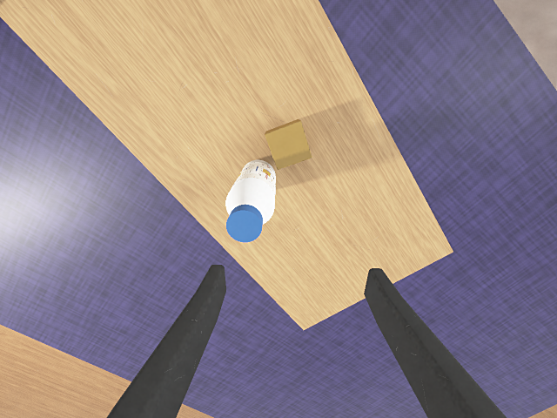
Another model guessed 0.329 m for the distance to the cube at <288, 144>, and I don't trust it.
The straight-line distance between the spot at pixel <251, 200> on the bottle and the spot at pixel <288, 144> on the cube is 0.103 m.
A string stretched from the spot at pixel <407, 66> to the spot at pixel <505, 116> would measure 0.15 m.
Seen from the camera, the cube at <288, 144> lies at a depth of 0.281 m.
